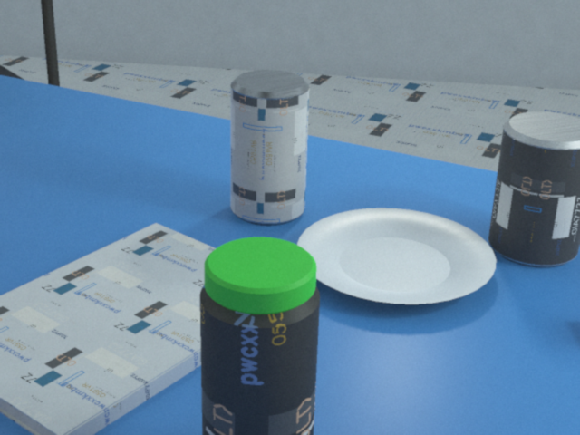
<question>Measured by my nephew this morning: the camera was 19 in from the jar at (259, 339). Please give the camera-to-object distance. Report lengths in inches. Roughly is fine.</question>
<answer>19 in</answer>
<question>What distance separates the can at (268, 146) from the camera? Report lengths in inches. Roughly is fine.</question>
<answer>Around 32 in</answer>
